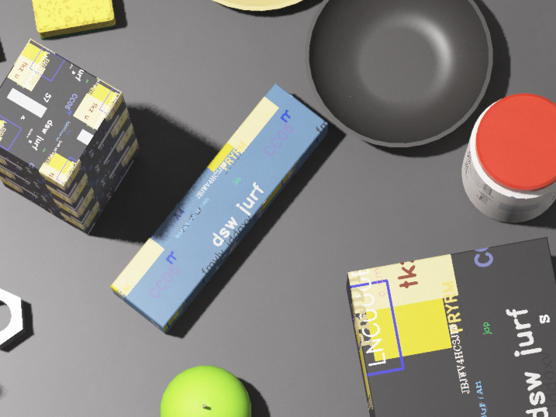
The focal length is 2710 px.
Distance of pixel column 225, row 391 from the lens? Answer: 6.2 ft.
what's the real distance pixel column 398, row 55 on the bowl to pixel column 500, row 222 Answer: 0.5 ft.
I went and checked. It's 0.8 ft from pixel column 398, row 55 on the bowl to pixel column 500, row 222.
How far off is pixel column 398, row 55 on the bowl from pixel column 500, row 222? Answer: 0.8 ft.
